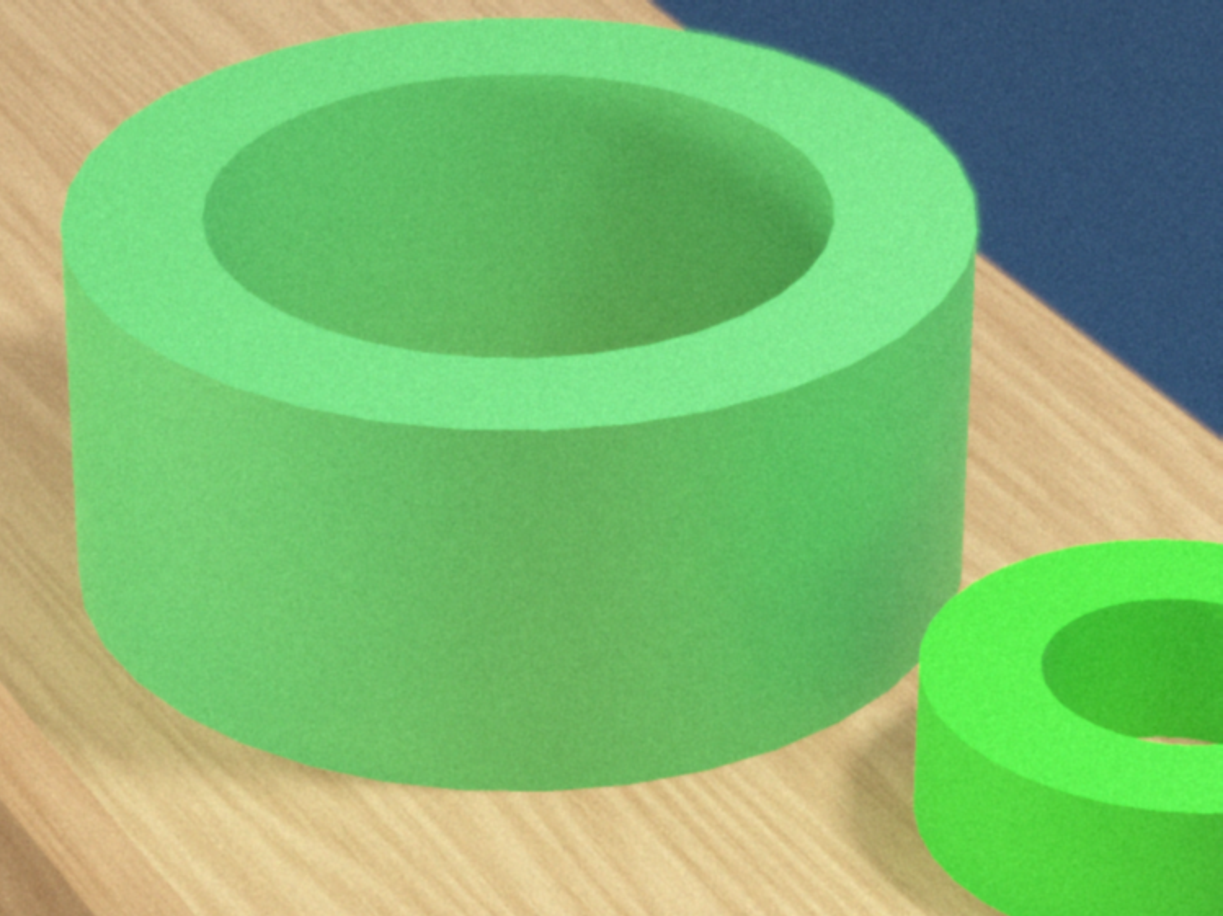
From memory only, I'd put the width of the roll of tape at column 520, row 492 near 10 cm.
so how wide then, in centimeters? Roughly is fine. roughly 11 cm
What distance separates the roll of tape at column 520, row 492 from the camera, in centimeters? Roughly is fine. roughly 62 cm
